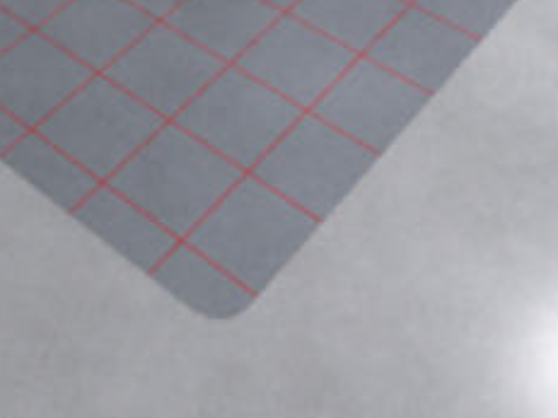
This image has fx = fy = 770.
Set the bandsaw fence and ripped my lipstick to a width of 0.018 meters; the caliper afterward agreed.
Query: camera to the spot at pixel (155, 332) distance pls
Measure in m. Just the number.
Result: 0.231
